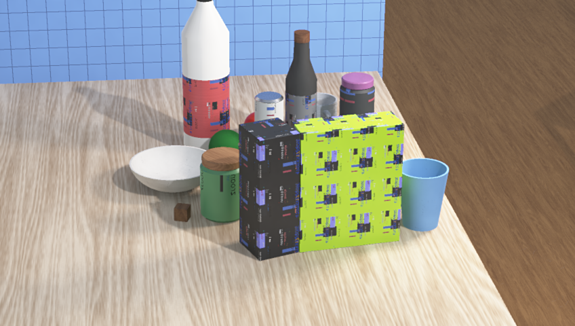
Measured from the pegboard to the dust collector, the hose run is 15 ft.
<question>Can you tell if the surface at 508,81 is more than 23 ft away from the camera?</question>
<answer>Nope</answer>
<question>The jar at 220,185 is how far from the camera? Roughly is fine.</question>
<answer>The jar at 220,185 sits about 8 ft away.</answer>
